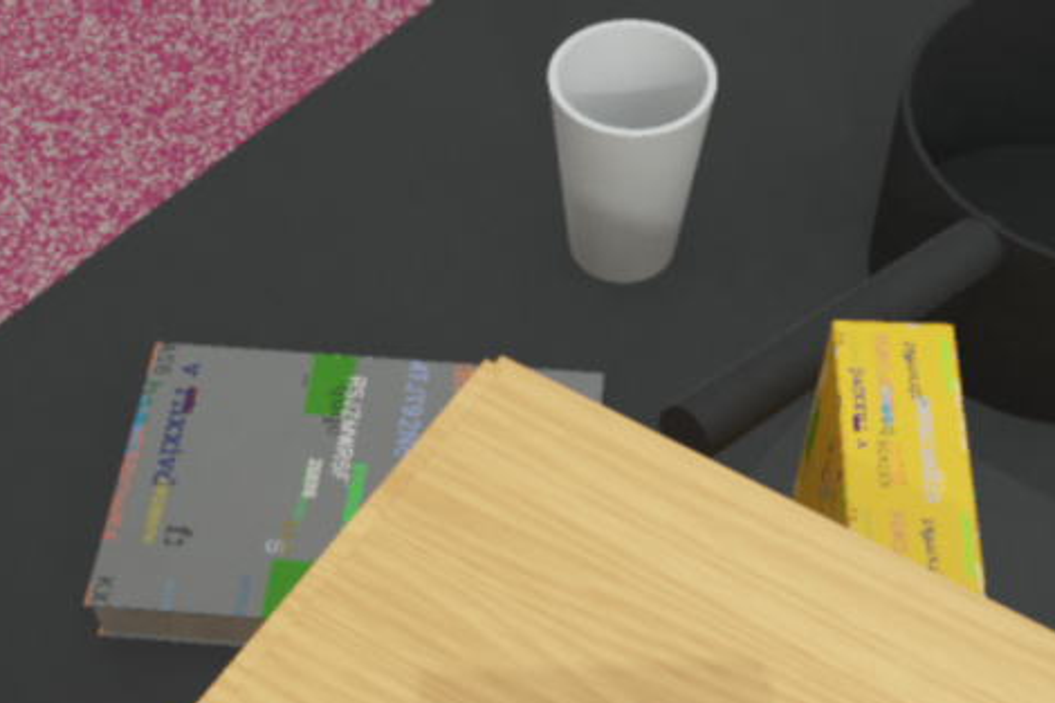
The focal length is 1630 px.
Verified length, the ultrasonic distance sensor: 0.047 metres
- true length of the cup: 0.11 metres.
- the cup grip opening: 0.06 metres.
